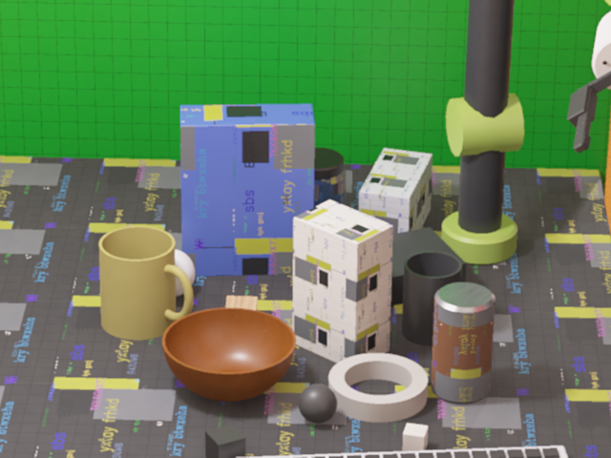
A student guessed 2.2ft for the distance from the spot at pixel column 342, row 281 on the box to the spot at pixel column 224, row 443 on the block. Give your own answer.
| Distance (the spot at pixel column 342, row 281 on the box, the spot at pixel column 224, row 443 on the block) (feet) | 0.9 |
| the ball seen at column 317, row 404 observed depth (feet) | 8.9 |
